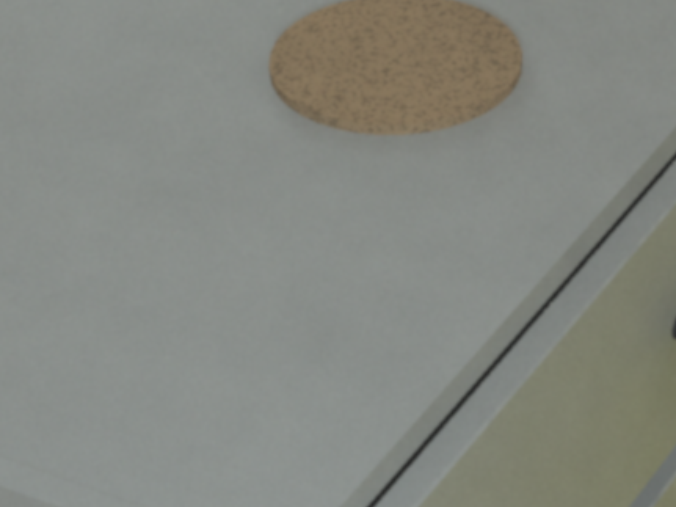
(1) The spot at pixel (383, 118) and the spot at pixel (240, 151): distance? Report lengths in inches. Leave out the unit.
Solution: 2
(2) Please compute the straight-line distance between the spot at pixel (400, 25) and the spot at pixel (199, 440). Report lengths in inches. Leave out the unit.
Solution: 10
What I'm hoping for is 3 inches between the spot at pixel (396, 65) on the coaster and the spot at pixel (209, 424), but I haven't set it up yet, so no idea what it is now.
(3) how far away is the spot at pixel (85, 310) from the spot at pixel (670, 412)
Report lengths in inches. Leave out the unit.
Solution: 9
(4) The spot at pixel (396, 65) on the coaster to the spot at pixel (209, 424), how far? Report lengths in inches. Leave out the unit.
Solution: 8
